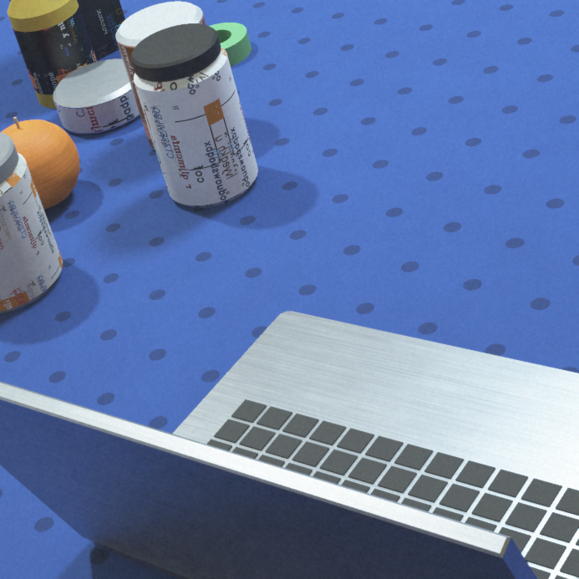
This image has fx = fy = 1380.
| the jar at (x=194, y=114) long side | 0.141m |
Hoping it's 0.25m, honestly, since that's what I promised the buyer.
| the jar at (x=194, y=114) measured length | 0.141m |
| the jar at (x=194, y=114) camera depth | 1.025m |
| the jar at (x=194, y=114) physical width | 0.072m |
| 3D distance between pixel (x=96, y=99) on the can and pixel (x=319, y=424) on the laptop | 0.488m |
